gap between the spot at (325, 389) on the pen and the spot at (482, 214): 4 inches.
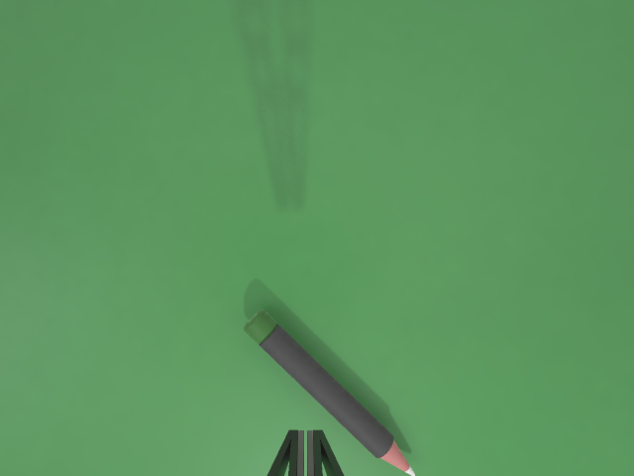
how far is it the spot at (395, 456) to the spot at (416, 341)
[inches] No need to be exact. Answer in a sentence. It comes to 2 inches.
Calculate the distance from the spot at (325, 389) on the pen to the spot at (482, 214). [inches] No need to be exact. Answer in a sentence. It comes to 4 inches.
